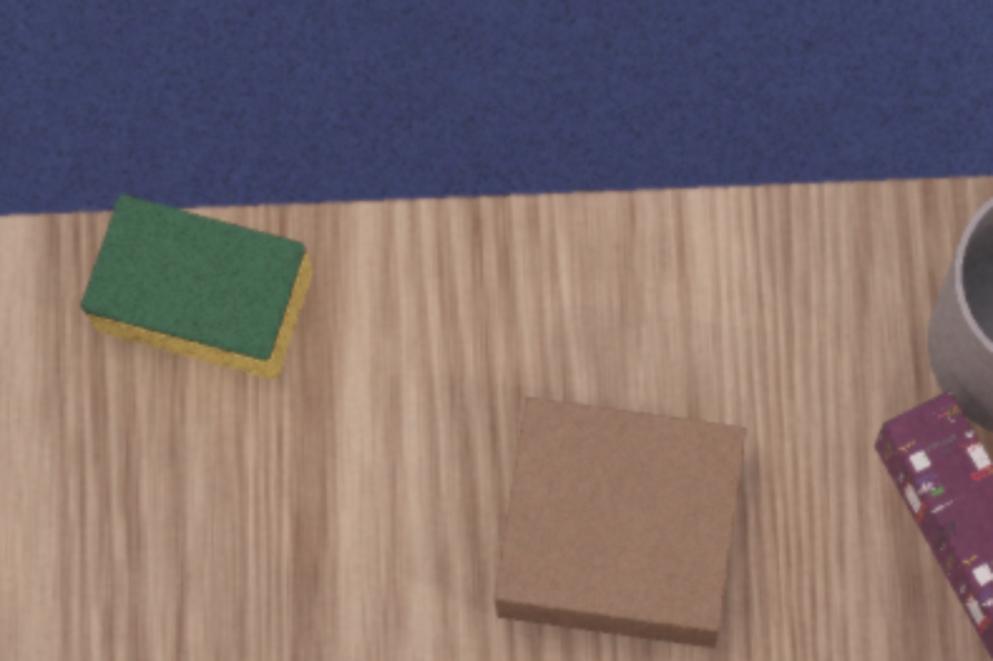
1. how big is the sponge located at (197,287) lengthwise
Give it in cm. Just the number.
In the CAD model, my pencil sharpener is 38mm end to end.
9.3
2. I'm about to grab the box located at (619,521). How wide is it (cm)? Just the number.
9.8
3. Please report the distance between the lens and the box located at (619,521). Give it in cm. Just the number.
106.3
